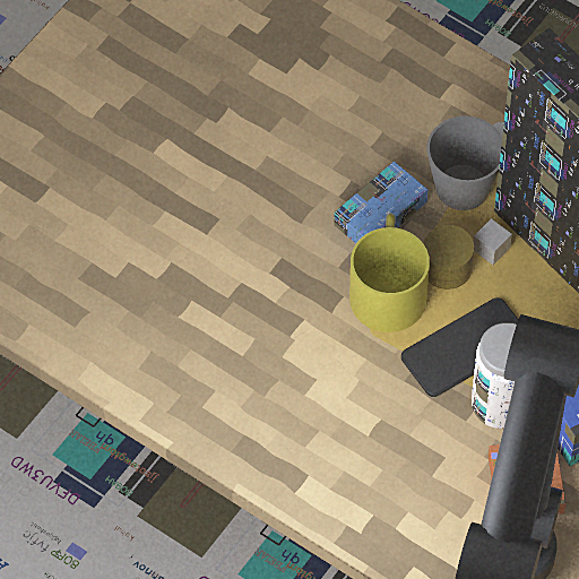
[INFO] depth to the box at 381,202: 336cm.
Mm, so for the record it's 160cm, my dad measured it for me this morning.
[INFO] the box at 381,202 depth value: 160cm.
